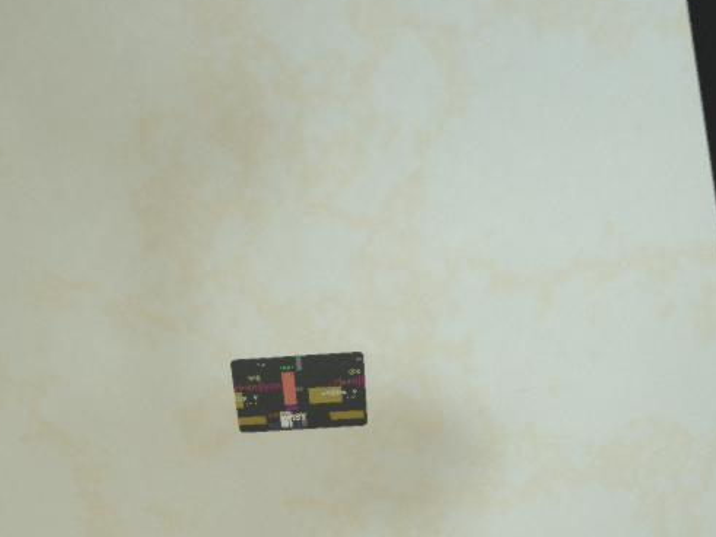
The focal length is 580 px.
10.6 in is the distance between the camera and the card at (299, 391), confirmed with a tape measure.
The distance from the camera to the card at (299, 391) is 10.6 in.
